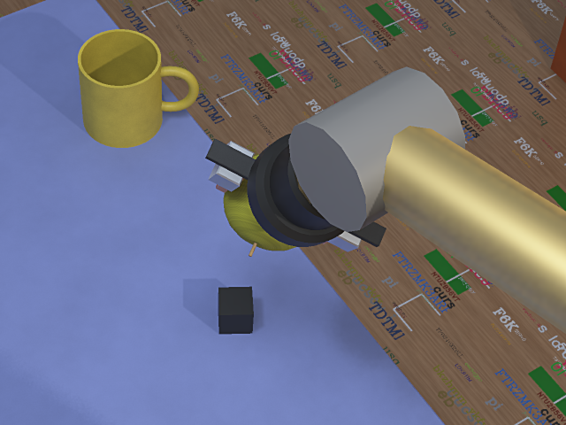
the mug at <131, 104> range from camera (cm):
129.4
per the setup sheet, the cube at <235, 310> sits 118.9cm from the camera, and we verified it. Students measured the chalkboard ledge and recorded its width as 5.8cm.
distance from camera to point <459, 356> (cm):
203.9
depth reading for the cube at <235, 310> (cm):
118.9
